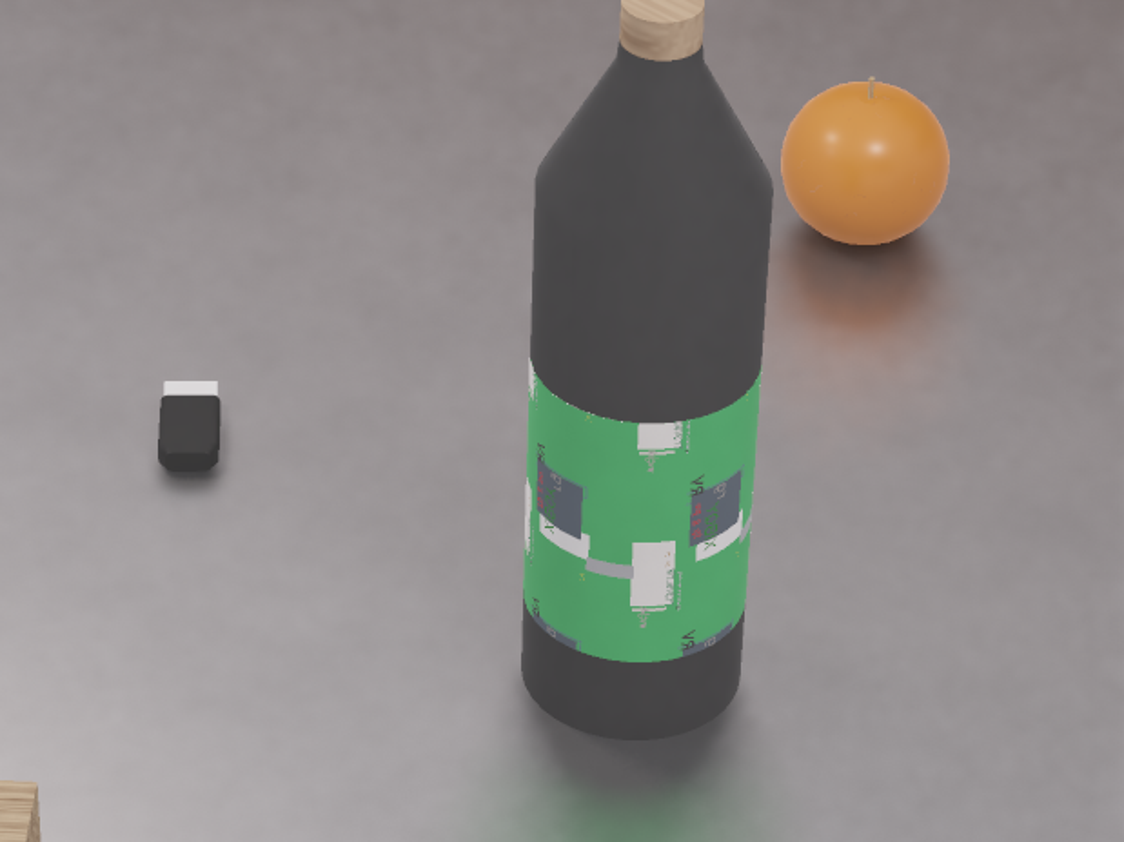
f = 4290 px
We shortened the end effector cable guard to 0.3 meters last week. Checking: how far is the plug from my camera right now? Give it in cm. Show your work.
True size ≈ 2.5 cm
Edge pixels: (160, 426), (218, 426)
Size in the image = 218 − 160 = 58 px
Depth = focal length × true size ÷ size in the image = 4290 × 2.5 ÷ 58 = 184.9 cm
